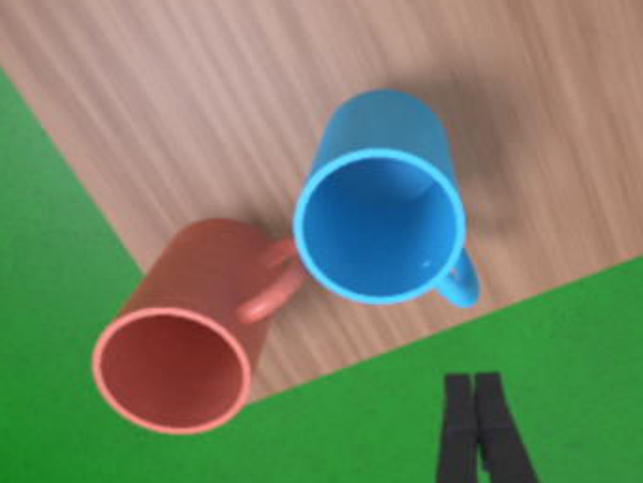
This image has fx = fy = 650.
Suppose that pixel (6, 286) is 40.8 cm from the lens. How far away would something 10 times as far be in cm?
408 cm

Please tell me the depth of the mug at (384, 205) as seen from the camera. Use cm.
about 35.6 cm

